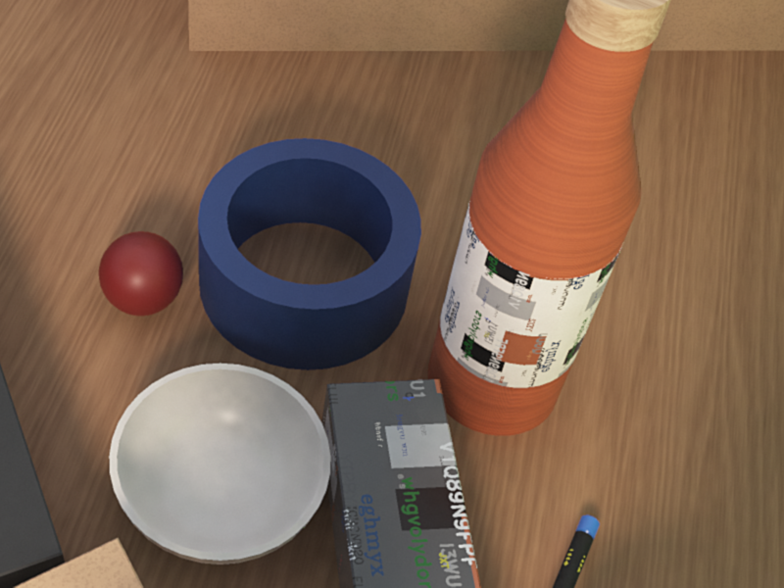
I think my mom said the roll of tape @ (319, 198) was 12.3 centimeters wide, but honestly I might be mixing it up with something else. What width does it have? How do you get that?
Distance from the camera ≈ 54.2 cm
Opposite edges: (199, 254), (416, 254)
Size in the image = 416 − 199 = 217 px
Focal length ≈ 1210 px
Physical size = distance from the camera × size in the image ÷ focal length = 54.2 × 217 ÷ 1210 = 9.7 cm
